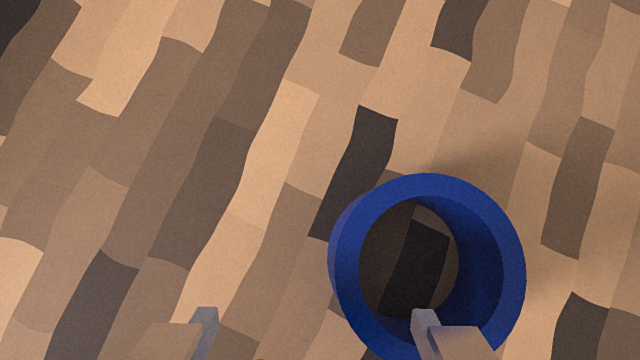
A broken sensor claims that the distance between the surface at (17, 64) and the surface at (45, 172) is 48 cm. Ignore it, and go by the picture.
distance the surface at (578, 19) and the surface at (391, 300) 25.3 cm.
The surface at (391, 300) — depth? 20.5 cm.
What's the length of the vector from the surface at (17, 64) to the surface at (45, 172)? 7.8 cm.
